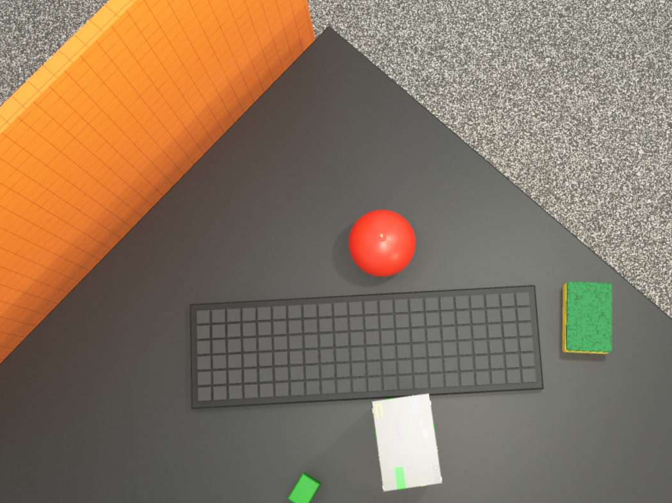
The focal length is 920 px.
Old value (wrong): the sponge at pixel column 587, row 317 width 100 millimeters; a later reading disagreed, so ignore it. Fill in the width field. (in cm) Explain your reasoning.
Distance ≈ 113.5 cm
Opposite edges: (562, 317), (611, 317)
Apparent size = 611 - 562 = 49 px
Physical size = distance · apparent size / focal length = 113.5 · 49 / 920 = 6.0 cm
